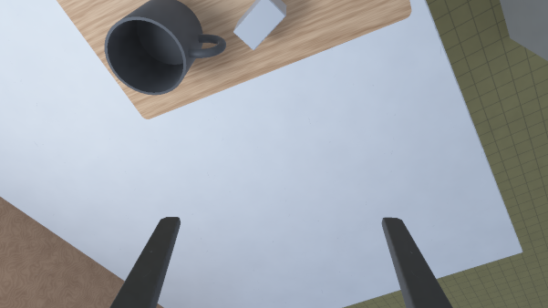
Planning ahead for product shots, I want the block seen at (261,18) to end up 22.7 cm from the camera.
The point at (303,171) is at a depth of 56.4 cm.
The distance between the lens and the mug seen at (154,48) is 44.8 cm.
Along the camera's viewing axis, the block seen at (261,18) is 37.7 cm out.
